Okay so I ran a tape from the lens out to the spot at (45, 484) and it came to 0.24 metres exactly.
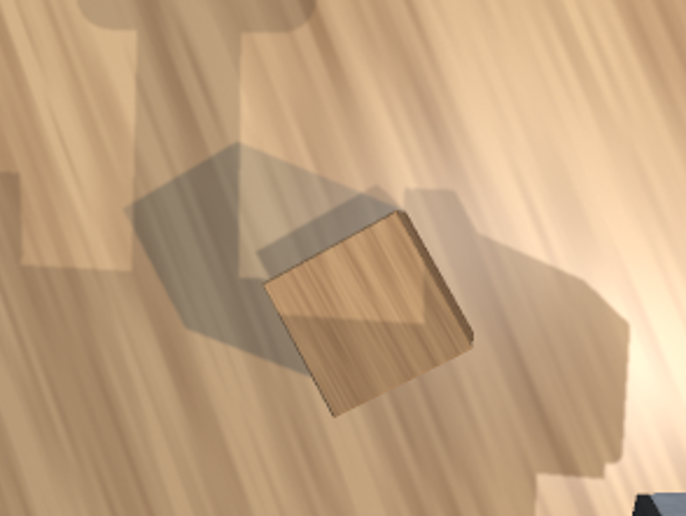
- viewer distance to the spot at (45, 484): 0.24 metres.
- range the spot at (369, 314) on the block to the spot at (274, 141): 0.052 metres.
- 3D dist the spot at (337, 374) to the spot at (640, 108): 0.083 metres.
